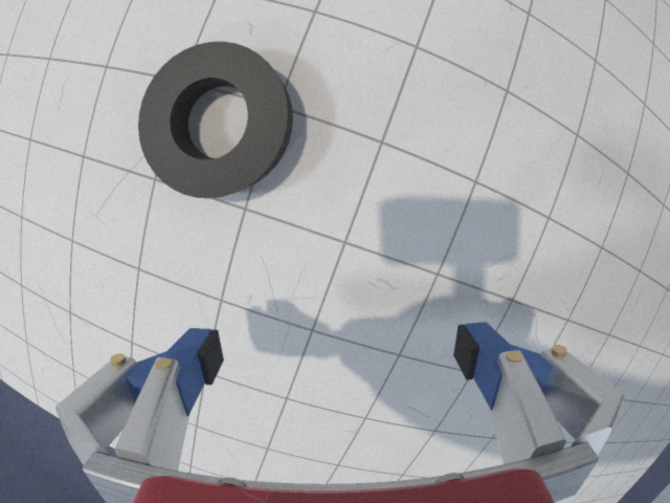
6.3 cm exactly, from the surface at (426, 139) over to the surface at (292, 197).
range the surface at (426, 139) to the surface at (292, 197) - 6.3 cm
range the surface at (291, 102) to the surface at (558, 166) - 13.1 cm
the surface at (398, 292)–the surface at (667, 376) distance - 28.2 cm
